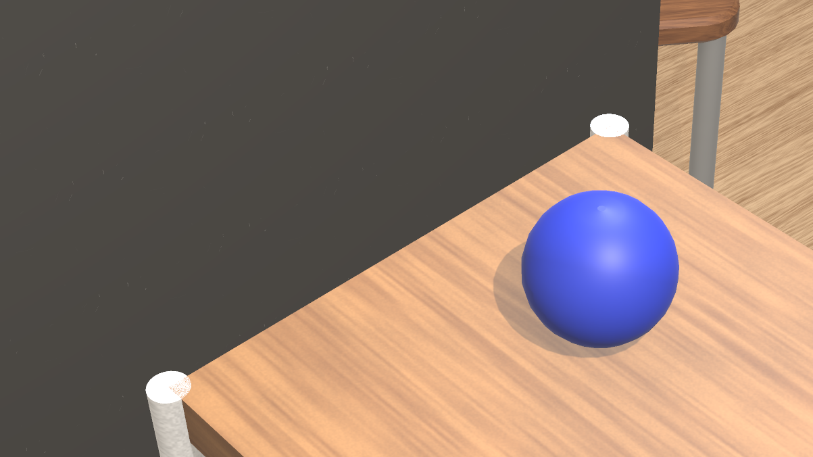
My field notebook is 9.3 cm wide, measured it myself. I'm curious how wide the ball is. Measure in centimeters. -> 3.9
